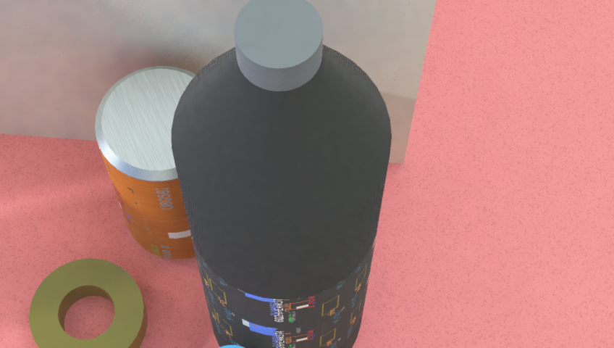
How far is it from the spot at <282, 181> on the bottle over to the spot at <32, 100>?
293 mm
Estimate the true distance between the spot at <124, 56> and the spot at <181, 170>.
183 mm
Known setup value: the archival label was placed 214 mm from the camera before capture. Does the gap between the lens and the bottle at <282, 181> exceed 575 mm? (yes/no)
no
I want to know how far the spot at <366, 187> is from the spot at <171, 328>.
257 mm
